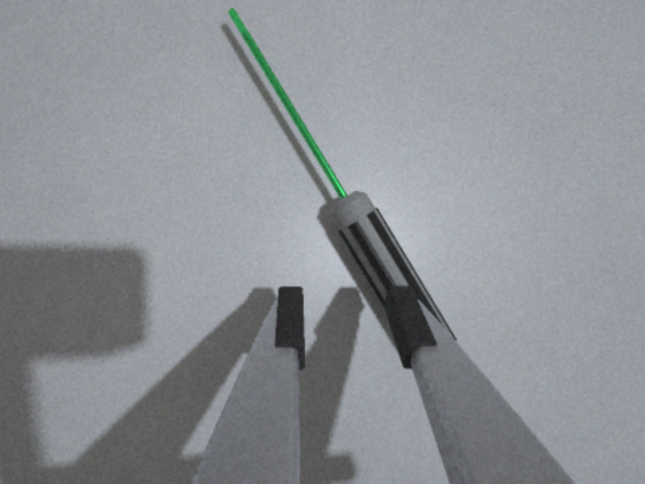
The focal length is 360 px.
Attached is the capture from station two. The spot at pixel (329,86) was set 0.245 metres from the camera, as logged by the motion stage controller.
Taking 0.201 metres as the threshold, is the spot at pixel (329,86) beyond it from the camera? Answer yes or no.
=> Yes.
